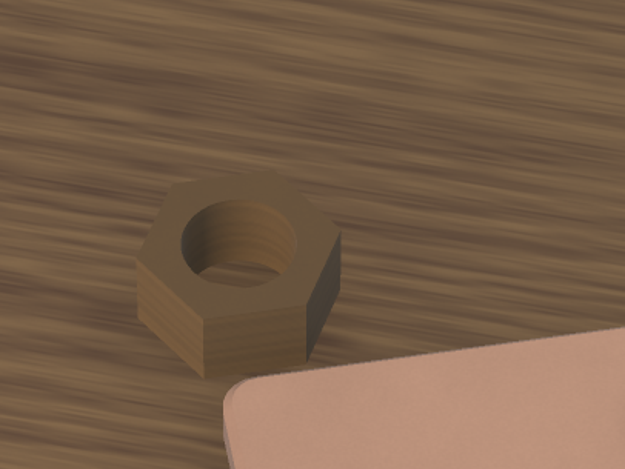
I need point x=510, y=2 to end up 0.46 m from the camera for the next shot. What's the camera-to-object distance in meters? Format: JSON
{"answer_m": 1.39}
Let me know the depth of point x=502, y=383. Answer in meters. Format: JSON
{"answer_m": 1.31}
